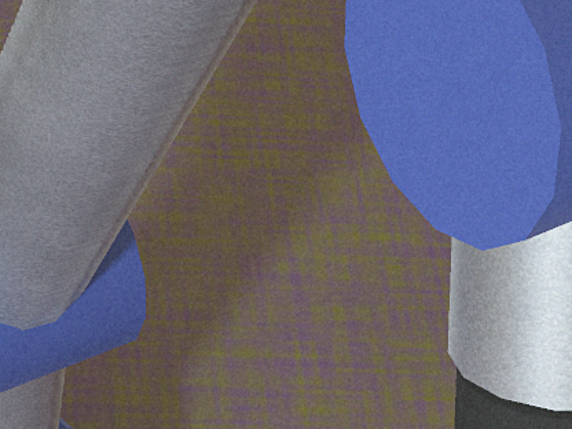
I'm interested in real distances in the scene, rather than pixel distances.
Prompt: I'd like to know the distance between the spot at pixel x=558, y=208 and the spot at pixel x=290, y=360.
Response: Roughly 17.8 inches.

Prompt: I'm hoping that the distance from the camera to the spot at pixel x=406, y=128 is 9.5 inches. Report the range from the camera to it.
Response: Maybe 16.4 inches.

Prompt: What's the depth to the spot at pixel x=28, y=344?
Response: It's 25 inches away.

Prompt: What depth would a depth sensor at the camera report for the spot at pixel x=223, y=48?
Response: Looks like 20.2 inches.

